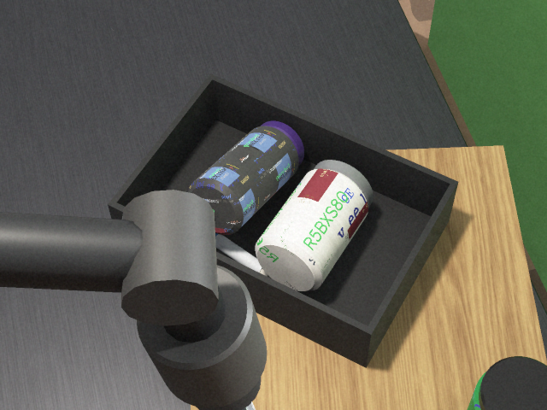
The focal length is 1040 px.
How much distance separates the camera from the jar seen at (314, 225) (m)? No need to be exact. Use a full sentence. The distance between the lens and the jar seen at (314, 225) is 1.03m.
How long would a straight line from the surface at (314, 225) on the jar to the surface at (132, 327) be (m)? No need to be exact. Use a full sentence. The straight-line distance between the surface at (314, 225) on the jar and the surface at (132, 327) is 0.22m.
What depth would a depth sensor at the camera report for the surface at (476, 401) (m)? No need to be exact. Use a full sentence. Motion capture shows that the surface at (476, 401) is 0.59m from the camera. The distance between the lens and the surface at (476, 401) is 0.59m.
